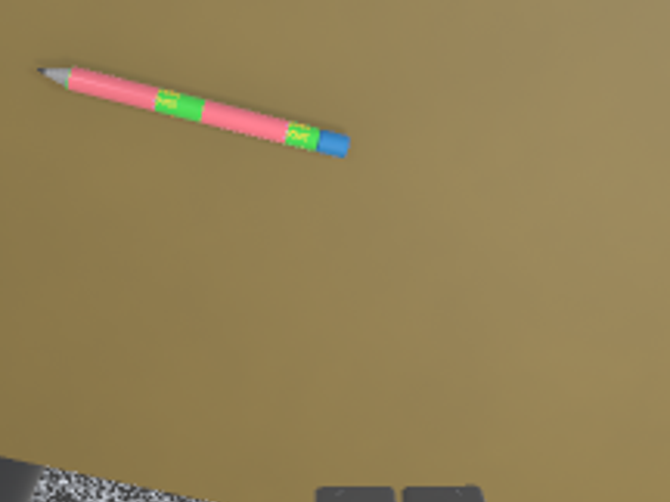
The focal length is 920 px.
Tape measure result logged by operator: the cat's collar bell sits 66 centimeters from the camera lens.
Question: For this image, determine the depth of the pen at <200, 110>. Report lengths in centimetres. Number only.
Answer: 38.9

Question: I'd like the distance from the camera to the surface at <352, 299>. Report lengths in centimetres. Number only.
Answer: 43.8

